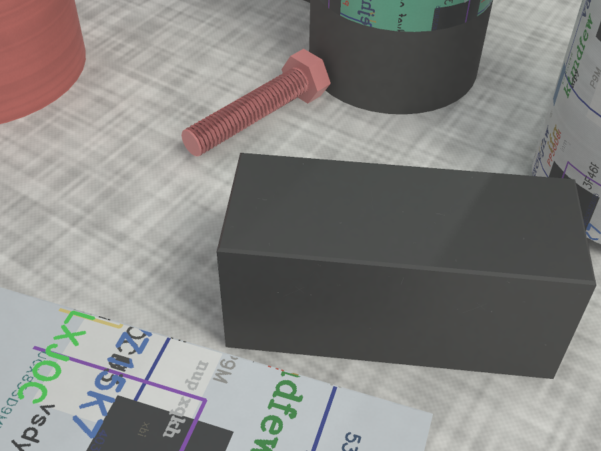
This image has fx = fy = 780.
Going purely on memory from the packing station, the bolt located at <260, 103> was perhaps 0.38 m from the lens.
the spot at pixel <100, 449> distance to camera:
0.183 m.
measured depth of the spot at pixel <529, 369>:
0.236 m.
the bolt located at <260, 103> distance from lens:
0.31 m.
